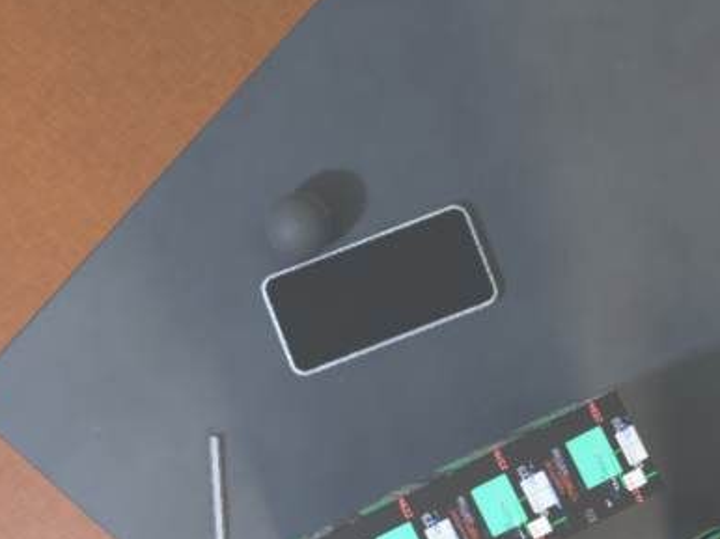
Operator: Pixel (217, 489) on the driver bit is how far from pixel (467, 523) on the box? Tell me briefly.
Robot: Somewhere around 0.311 meters.
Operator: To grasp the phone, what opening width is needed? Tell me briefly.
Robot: 0.068 meters
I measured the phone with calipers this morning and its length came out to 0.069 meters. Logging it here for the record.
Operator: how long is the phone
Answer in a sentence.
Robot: It's 0.069 meters, as stated.
